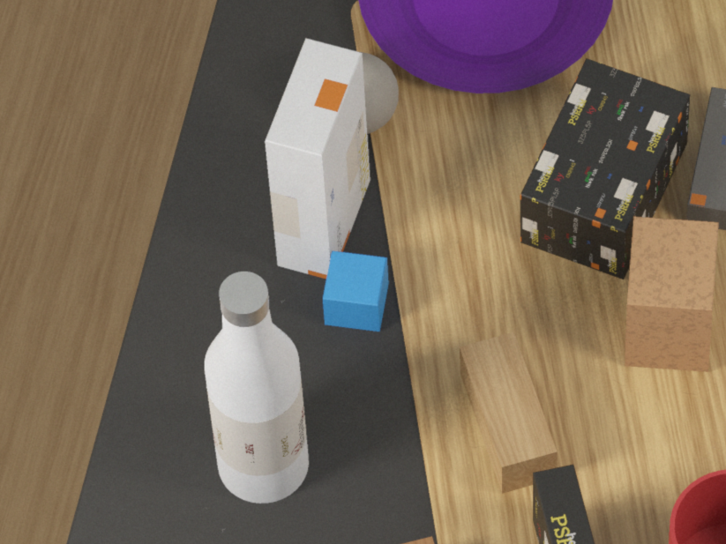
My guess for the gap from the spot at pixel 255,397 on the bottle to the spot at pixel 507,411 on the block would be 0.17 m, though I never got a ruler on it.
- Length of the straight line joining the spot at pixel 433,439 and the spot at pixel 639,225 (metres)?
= 0.2
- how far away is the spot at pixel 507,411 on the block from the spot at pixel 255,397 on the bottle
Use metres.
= 0.19
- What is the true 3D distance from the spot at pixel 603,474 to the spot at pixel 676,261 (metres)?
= 0.15
